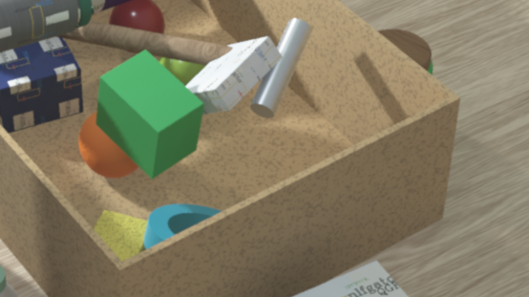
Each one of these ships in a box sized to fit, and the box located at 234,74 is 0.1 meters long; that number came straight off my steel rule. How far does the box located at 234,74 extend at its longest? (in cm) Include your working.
True span = 10.0 cm (your figure)
There's nothing to calculate: the length is 10.0 cm.
